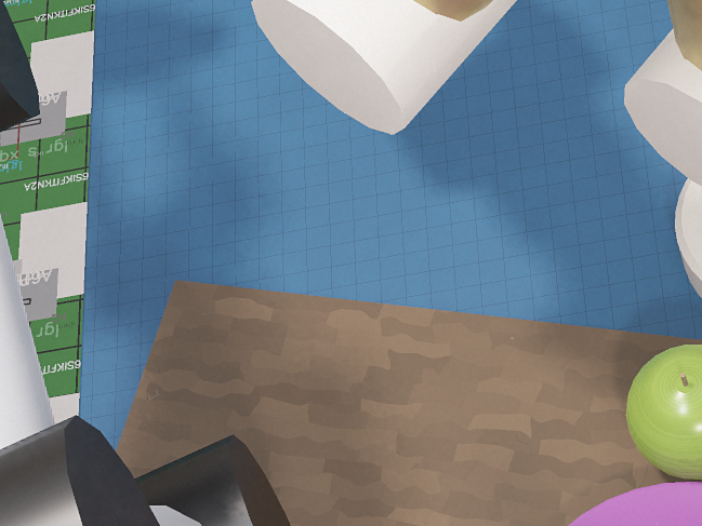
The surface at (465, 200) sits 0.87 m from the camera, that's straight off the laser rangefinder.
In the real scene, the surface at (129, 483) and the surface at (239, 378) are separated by 0.37 m, point to point.
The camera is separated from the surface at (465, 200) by 0.87 m.
